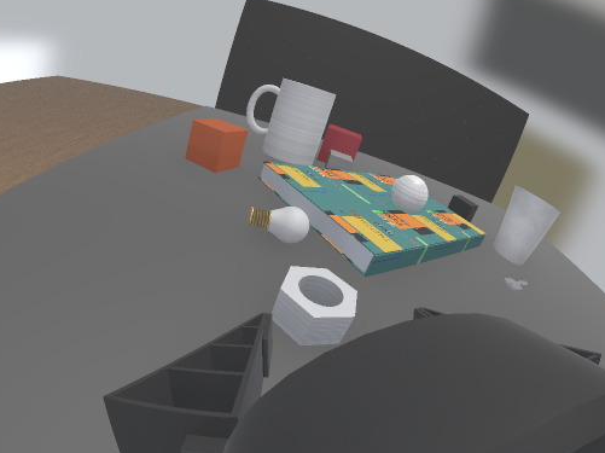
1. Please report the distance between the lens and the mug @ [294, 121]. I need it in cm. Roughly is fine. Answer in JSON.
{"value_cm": 40}
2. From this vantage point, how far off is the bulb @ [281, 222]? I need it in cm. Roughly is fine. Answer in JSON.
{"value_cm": 22}
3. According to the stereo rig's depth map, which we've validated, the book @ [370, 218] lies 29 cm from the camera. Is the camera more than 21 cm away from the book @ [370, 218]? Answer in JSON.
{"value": true}
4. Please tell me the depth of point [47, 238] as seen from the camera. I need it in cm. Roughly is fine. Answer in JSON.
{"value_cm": 15}
